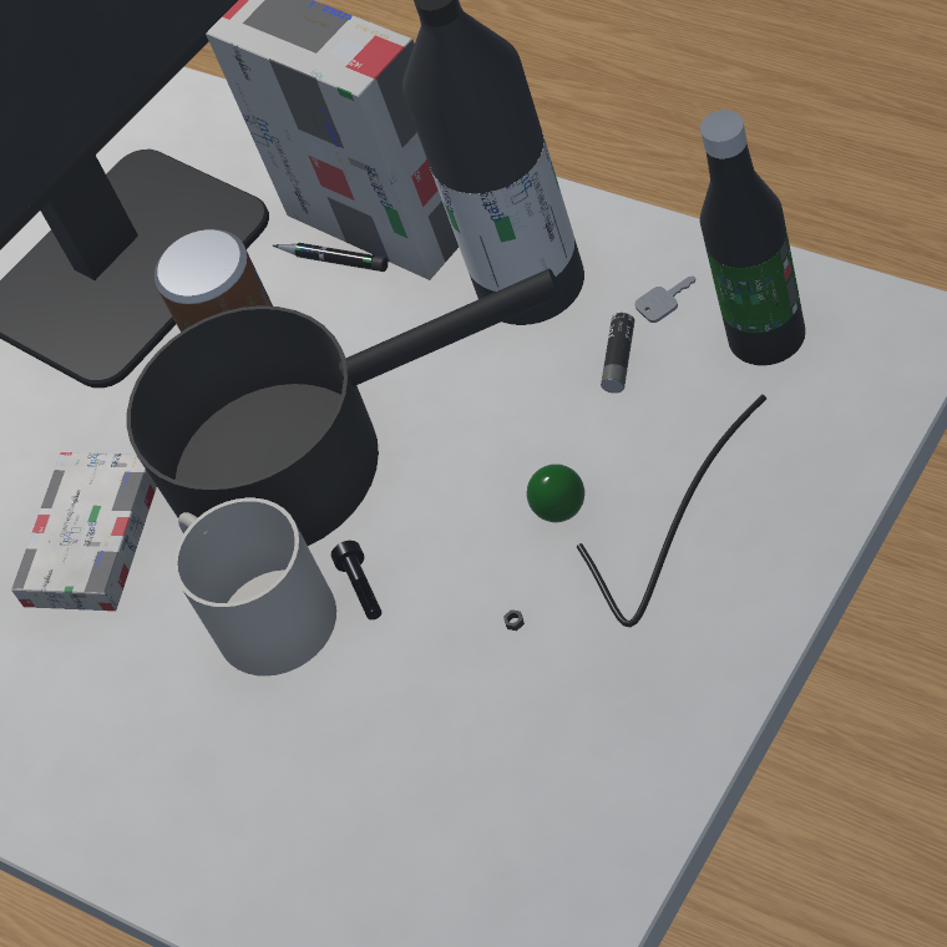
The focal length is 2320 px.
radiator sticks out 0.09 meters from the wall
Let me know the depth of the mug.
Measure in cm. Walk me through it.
True size ≈ 8.9 cm
Endpoints: (197, 613), (310, 553)
Size in the image = √((310 − 197)² + (613 − 553)²) = 128 px
Distance = focal length × true size / size in the image = 2320 × 8.9 / 128 = 161.3 cm
